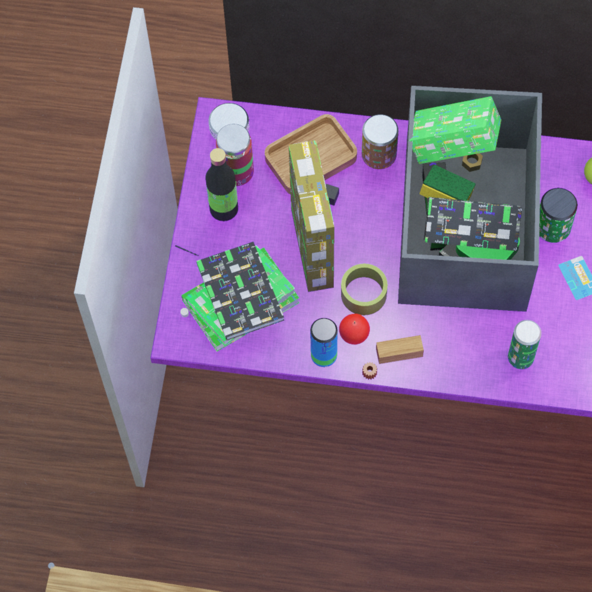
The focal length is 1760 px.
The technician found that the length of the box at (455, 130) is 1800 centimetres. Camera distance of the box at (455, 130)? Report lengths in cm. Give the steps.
1800 centimetres can't be right, so I'll go by the picture.
Physical span ≈ 18.1 cm
Edges: (410, 139), (500, 121)
Span in the image = √((500 − 410)² + (139 − 121)²) = 92 px
Depth = focal length × physical span ÷ span in the image = 1760 × 18.1 ÷ 92 = 346.3 cm
